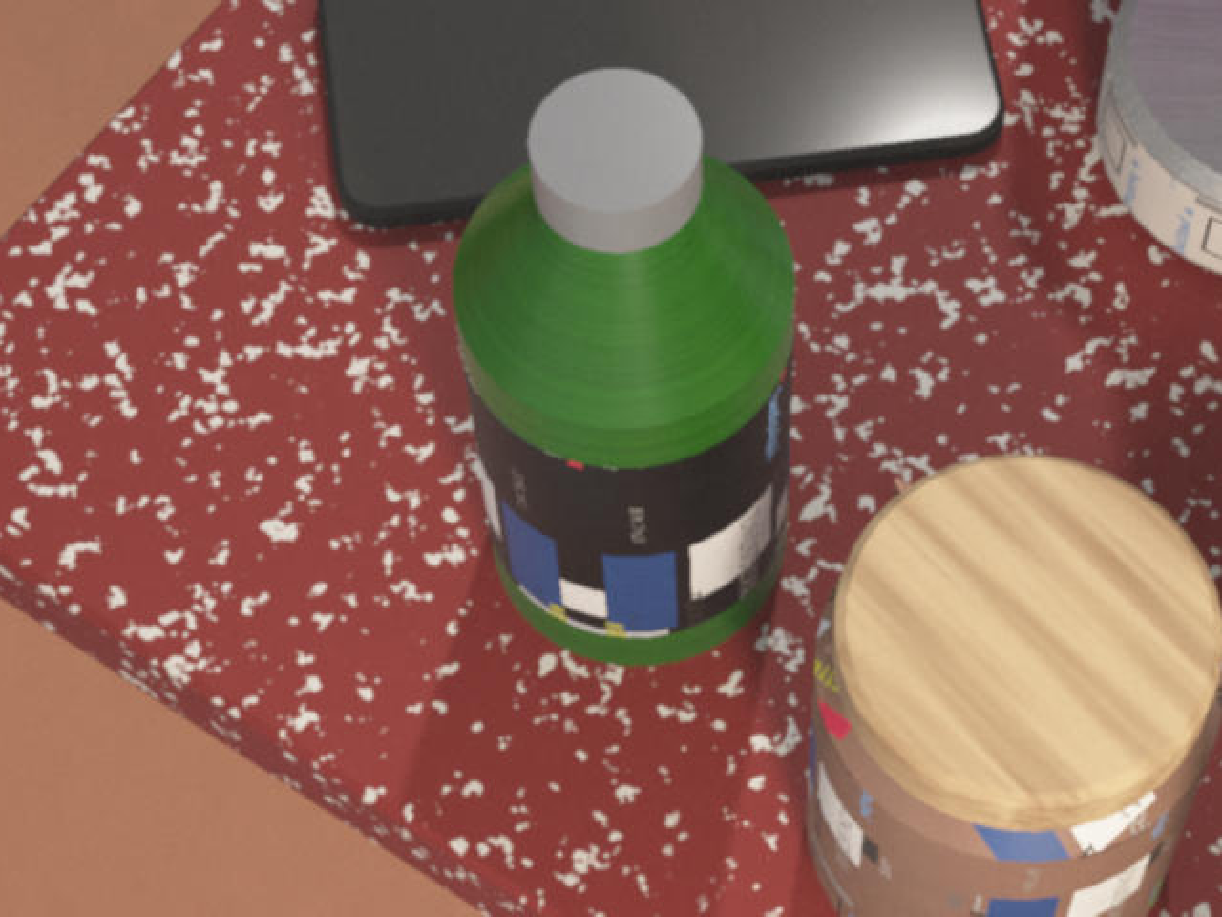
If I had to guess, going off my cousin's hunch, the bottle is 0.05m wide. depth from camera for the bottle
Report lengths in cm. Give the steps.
Physical size ≈ 6.1 cm
Endpoints: (464, 367), (791, 367)
Size in the image = 791 - 464 = 327 px
Focal length ≈ 2930 px
Depth = focal length × physical size / size in the image = 2930 × 6.1 / 327 = 54.7 cm
